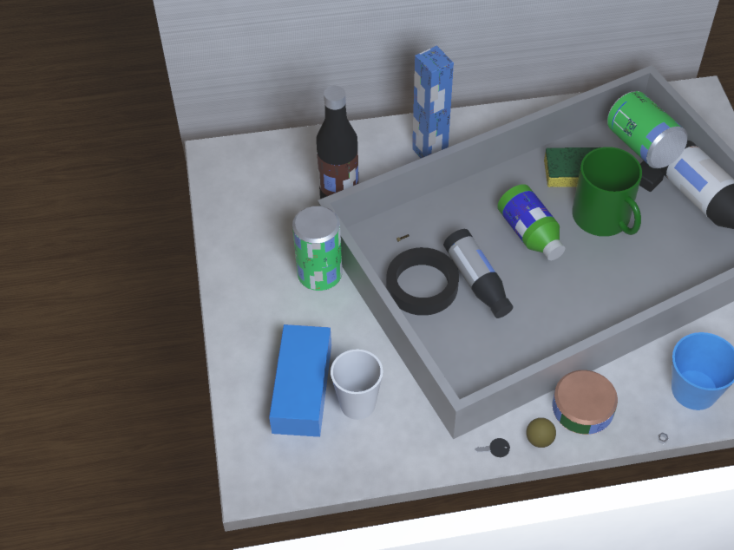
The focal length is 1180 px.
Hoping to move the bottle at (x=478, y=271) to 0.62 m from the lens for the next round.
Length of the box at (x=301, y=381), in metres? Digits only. 0.15
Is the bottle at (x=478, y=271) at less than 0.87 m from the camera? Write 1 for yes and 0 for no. 0
